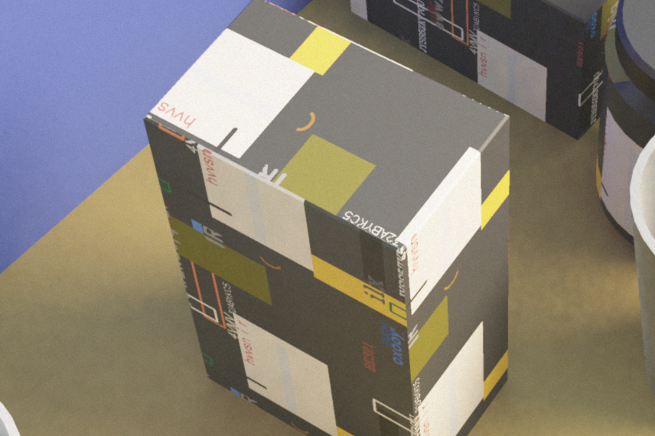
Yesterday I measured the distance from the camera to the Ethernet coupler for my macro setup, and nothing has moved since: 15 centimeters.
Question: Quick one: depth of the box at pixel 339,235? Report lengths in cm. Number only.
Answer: 54.4

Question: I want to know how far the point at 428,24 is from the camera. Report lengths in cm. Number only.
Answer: 75.8

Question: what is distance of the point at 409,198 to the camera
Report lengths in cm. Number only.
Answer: 54

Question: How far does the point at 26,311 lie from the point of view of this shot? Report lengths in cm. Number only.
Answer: 71.6

